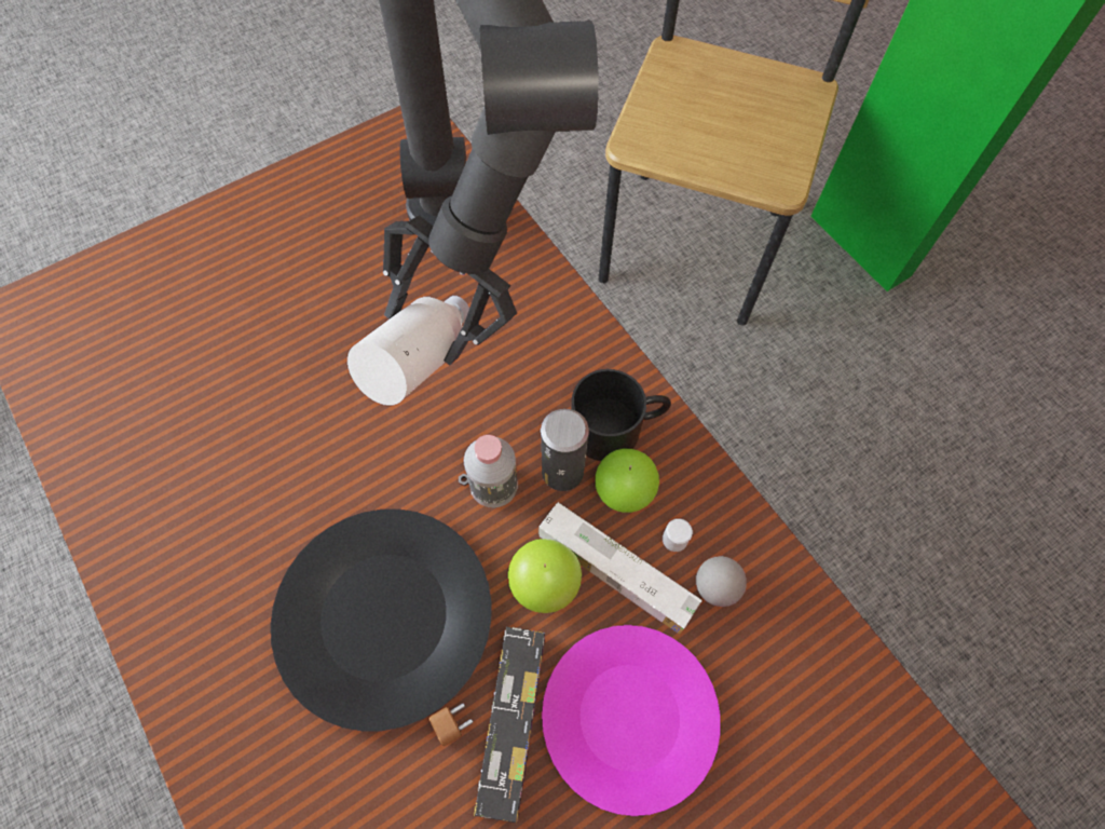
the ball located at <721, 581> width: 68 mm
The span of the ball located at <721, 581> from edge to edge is 68 mm.
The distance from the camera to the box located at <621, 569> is 1120 mm.
